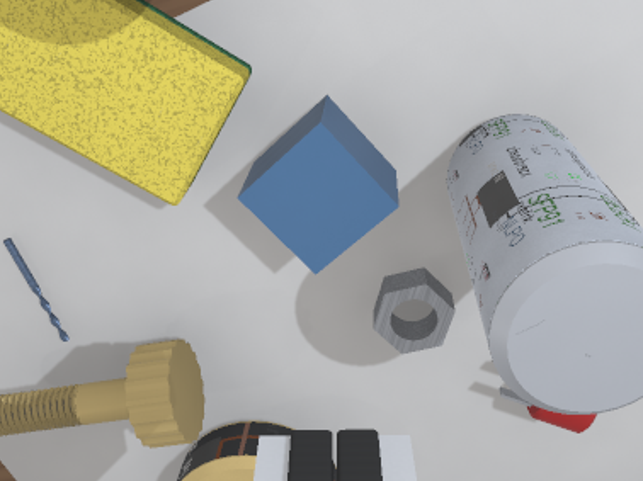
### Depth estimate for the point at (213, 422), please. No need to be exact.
Around 37 centimetres

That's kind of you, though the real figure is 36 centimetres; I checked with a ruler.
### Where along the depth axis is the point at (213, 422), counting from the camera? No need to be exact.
36 centimetres

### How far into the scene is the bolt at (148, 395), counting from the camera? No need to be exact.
Around 30 centimetres

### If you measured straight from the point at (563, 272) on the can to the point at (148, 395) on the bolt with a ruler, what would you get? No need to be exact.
Around 19 centimetres

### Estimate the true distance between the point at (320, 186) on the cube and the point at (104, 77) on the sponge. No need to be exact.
Around 9 centimetres

